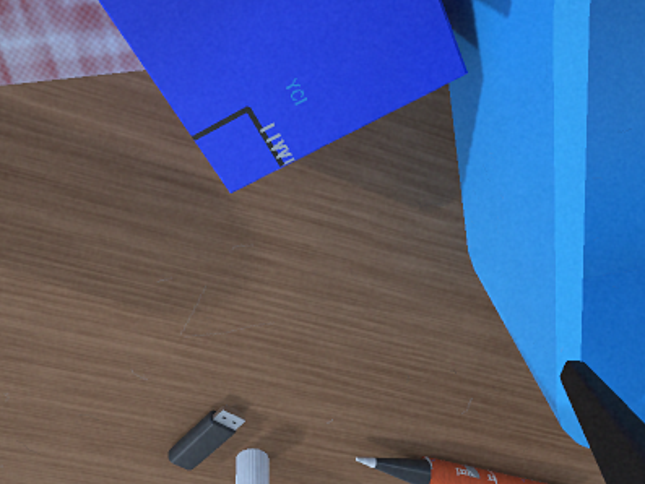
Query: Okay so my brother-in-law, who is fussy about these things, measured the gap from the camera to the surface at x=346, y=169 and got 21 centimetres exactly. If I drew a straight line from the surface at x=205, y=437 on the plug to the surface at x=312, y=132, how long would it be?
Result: 18.6 centimetres
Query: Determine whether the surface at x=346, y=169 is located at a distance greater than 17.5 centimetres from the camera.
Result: yes
